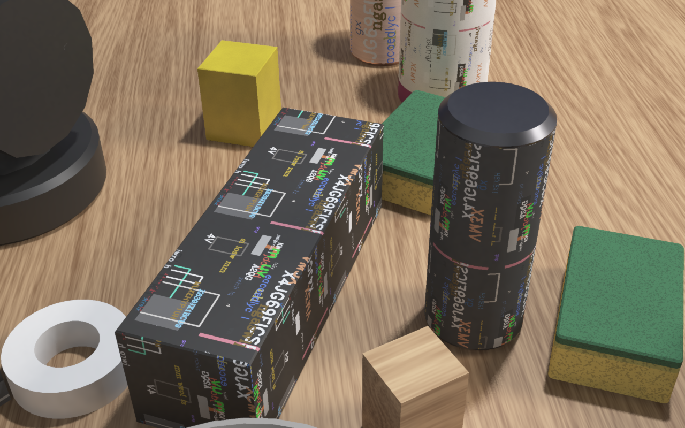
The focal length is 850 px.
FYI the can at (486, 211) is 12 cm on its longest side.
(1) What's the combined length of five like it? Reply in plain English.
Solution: It works out to 60 cm.
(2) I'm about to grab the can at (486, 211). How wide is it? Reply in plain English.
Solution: 4.4 cm wide.
